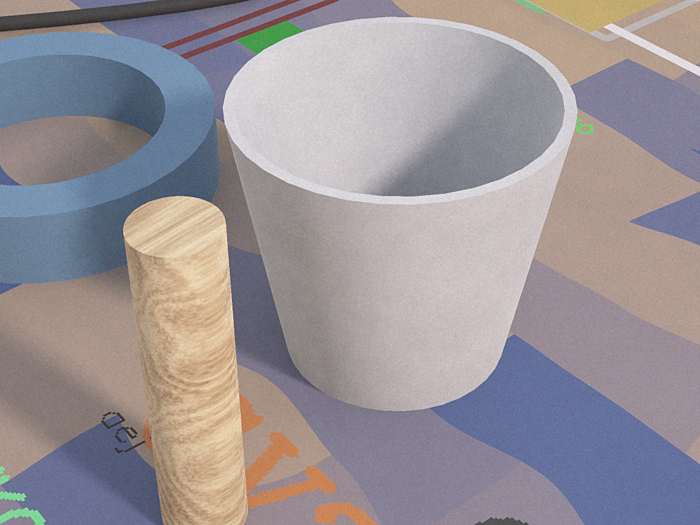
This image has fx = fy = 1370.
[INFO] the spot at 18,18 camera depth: 20 inches.
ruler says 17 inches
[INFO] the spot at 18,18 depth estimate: 17 inches.
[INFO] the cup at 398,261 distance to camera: 10 inches.
